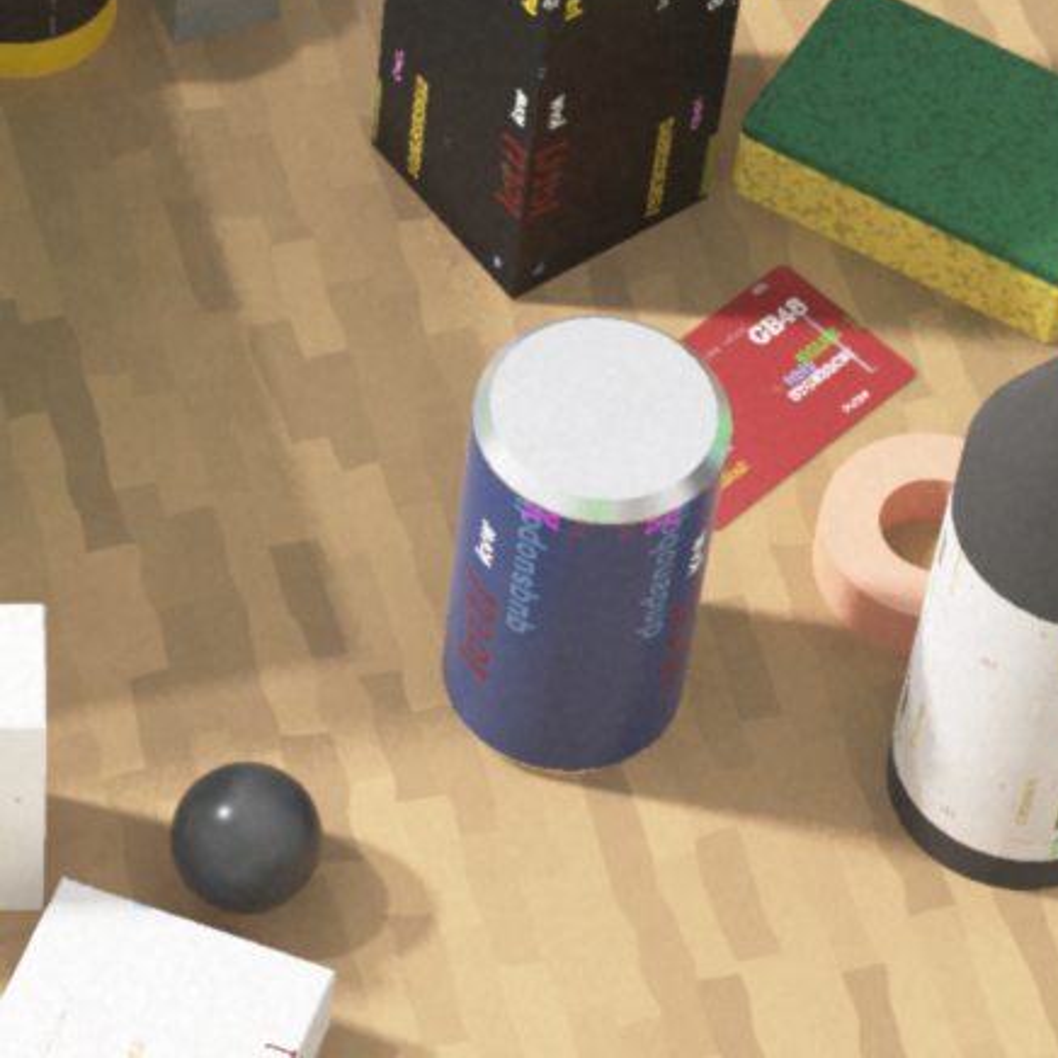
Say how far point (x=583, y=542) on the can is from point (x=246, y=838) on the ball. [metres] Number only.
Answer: 0.12
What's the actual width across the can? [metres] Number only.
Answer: 0.06
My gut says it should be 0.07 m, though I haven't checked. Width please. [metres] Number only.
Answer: 0.06
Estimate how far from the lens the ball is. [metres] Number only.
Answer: 1.35
